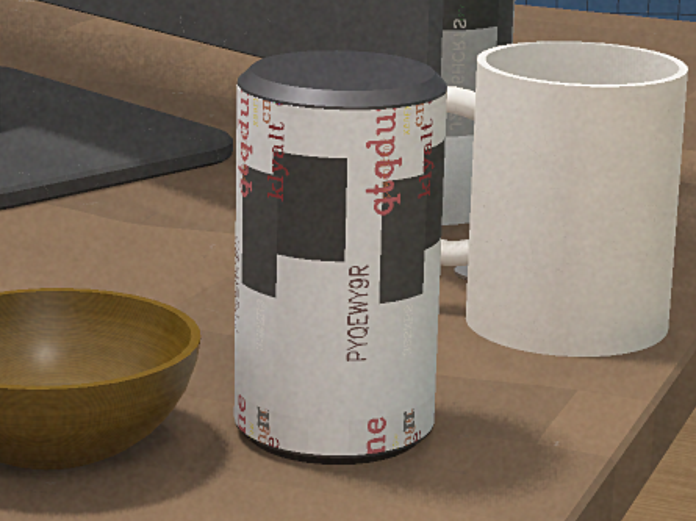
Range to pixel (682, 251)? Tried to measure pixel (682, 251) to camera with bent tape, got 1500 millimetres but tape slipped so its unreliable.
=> Approximately 906 millimetres.
